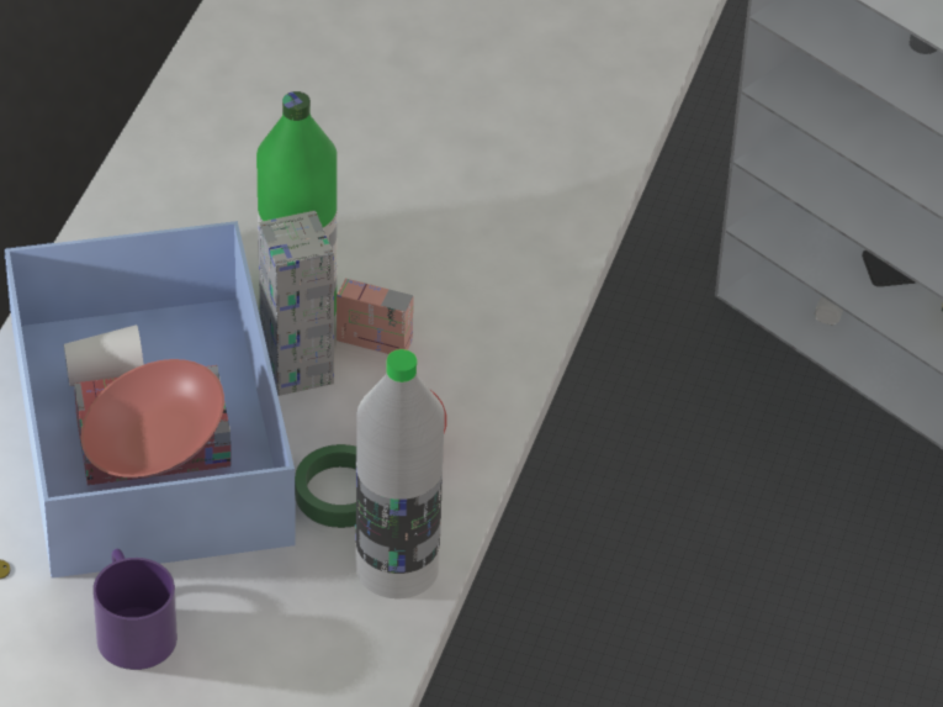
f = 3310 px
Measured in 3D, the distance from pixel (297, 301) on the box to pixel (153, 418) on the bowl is 20 cm.
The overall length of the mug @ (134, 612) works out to 11 cm.
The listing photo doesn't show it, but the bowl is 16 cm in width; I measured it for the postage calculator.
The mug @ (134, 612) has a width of 8 cm.
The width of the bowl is 16 cm.
